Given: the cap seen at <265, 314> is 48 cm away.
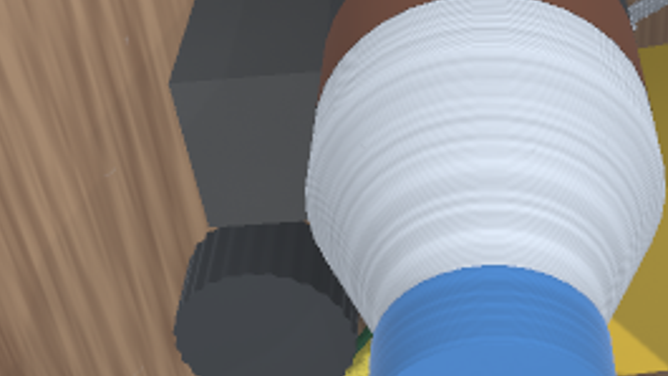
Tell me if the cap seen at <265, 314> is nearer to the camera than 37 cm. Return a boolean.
False

